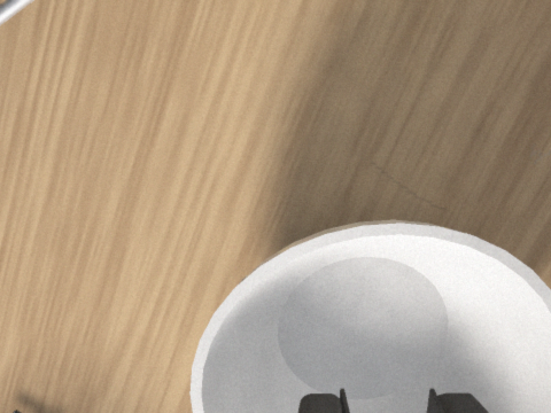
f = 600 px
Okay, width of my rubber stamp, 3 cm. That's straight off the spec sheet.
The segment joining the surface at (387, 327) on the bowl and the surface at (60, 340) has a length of 11 cm.
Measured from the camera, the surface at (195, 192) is 17 cm away.
